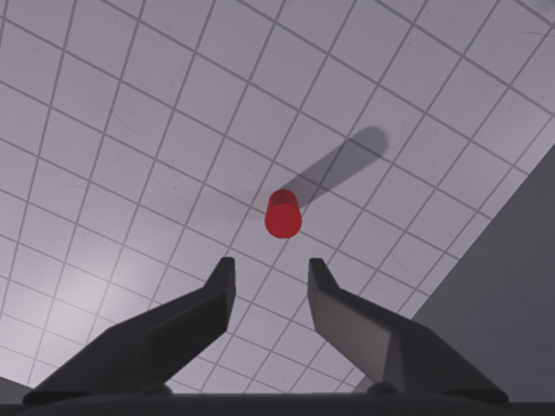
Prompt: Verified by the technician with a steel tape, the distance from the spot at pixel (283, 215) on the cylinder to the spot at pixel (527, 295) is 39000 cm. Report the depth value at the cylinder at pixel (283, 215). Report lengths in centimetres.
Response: 17.4 cm.

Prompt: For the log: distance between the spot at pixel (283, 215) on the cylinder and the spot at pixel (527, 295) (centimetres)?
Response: That 39000 cm doesn't fit this picture. I'd estimate 142.3 cm.

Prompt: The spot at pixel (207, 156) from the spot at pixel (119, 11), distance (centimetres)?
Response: 12.4 cm.

